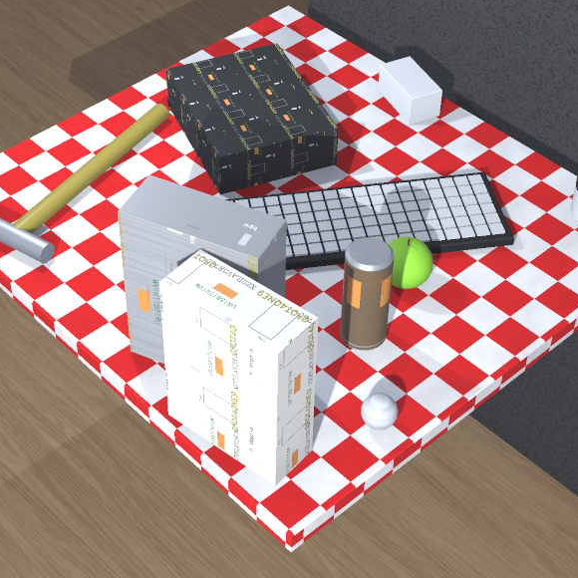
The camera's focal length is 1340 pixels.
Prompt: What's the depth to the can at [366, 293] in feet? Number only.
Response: 4.8

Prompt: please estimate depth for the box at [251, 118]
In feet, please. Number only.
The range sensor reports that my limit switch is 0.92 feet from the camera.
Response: 5.7

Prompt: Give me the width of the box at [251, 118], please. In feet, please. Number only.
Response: 0.6

